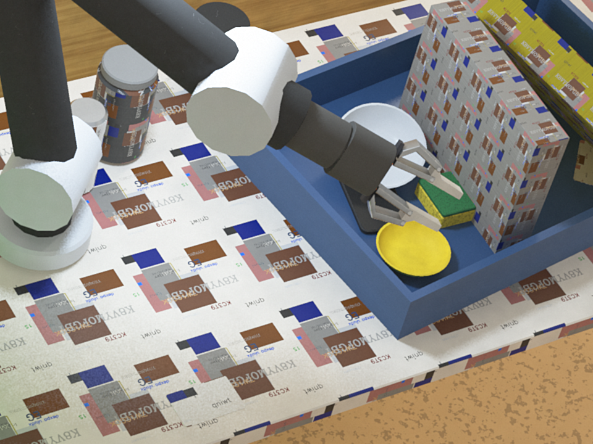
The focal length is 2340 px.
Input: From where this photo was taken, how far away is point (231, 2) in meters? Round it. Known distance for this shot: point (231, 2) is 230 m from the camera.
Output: 230 m can't be right. It looks like about 3.5 m.
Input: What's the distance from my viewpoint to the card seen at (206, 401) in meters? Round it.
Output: Somewhere near 2.9 m.
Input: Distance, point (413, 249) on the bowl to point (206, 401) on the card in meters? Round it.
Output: Close to 0.4 m.
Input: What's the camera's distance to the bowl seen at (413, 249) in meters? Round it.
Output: The camera is 3.1 m from the bowl seen at (413, 249).
